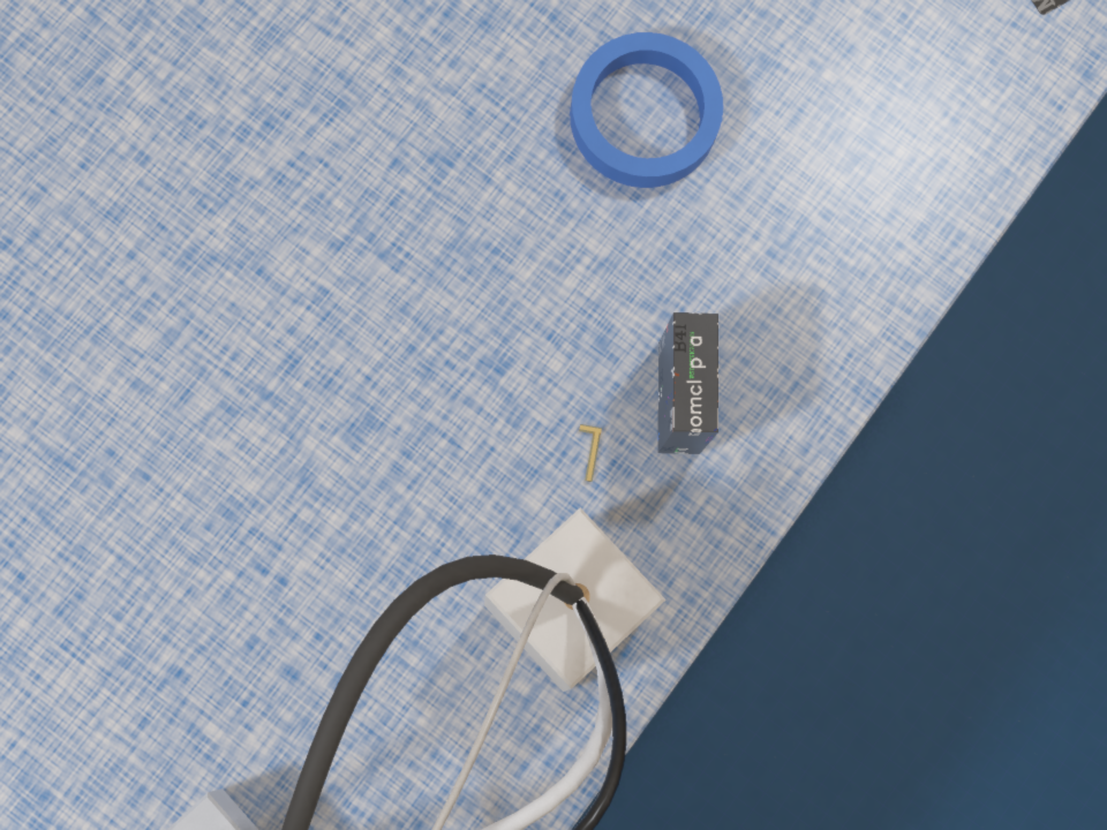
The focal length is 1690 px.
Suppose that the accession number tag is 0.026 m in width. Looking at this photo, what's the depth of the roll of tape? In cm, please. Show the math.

Physical size ≈ 9.9 cm
Edge pixels: (575, 86), (716, 133)
Size in the image = √((716 - 575)² + (133 - 86)²) = 149 px
Distance = focal length × physical size / size in the image = 1690 × 9.9 / 149 = 112.3 cm
